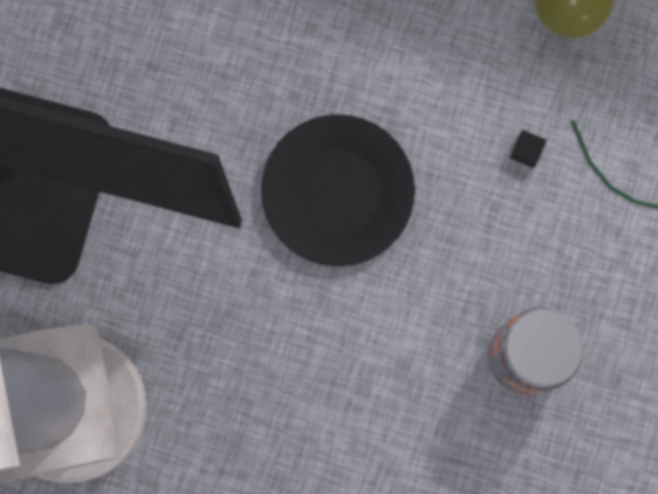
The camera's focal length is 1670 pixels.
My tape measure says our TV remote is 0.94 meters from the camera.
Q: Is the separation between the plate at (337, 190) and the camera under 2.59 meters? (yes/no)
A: yes
